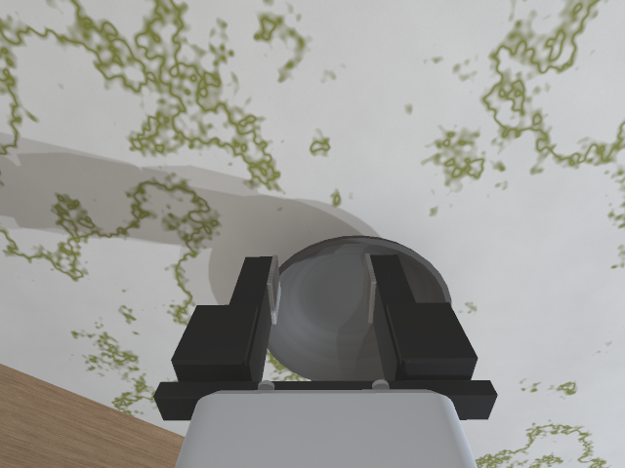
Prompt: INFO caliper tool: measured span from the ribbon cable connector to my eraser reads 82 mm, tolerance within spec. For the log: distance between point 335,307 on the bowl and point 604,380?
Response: 214 mm

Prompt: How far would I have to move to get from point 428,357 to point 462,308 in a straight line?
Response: 128 mm

